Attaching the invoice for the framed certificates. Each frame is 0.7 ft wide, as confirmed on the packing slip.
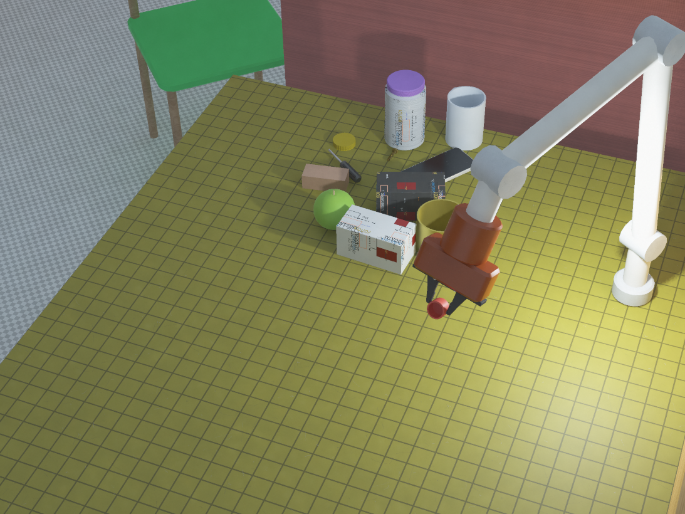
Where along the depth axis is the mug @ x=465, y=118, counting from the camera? 7.7 ft
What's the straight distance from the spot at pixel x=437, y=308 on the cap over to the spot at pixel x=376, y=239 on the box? 1.3 ft
